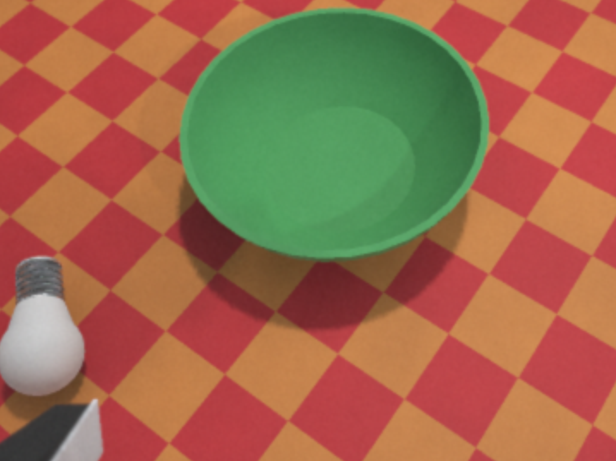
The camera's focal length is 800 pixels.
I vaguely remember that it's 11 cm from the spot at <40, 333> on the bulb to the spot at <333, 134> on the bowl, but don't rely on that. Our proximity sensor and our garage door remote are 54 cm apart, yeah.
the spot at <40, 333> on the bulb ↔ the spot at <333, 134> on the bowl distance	14 cm.
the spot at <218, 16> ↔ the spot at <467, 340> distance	20.2 cm.
